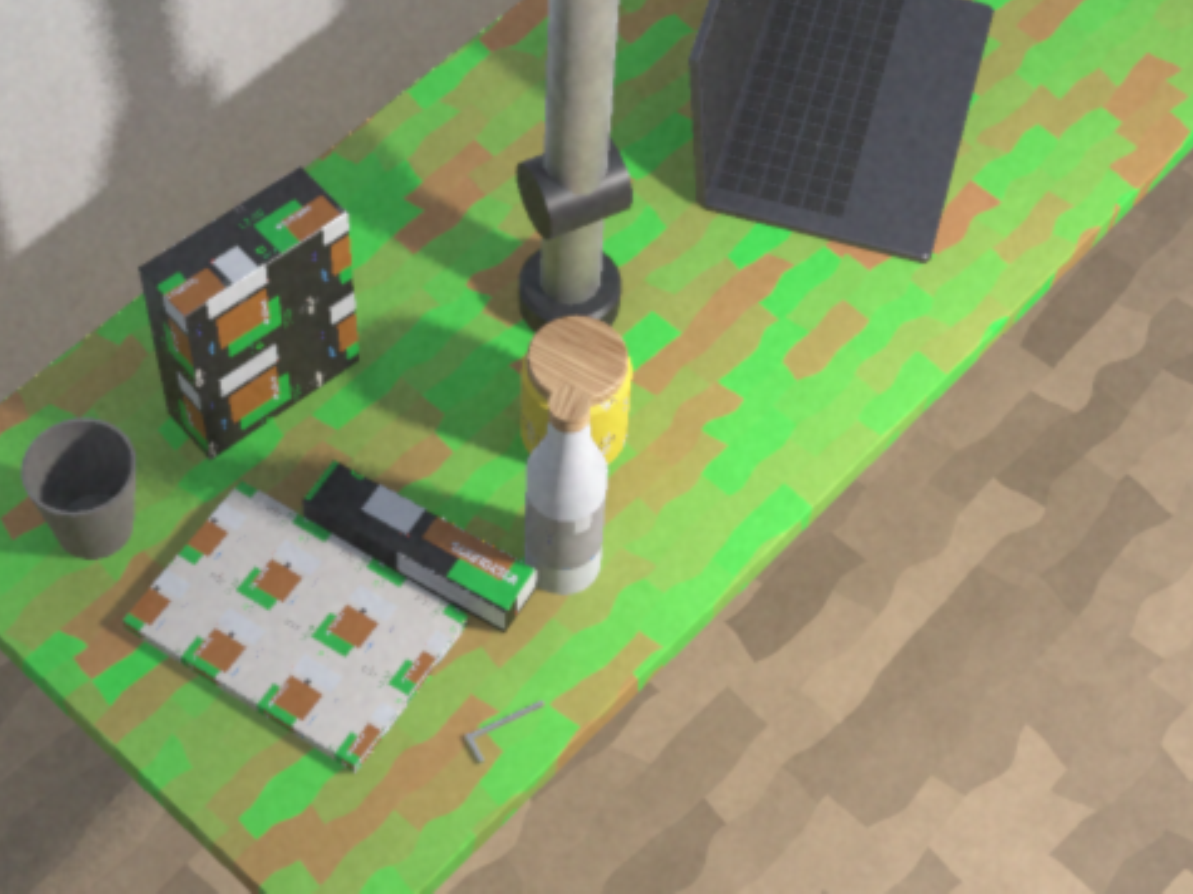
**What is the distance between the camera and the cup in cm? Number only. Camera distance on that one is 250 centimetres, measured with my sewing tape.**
250

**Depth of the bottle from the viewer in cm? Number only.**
233

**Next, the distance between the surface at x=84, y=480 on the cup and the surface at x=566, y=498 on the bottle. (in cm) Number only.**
52

